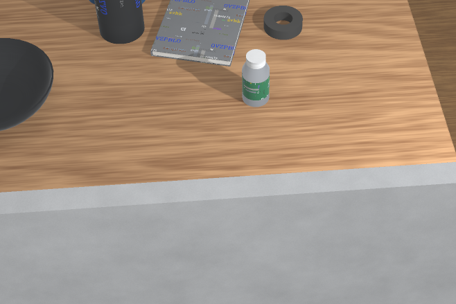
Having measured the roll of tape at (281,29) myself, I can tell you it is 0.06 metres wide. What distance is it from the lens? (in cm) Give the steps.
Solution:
Actual size = 6.0 cm (as stated)
Endpoints: (263, 22), (302, 22)
Size in pixels = 302 − 263 = 39 px
Focal length ≈ 860 px
Depth = focal length × actual size ÷ size in pixels = 860 × 6.0 ÷ 39 = 132.3 cm
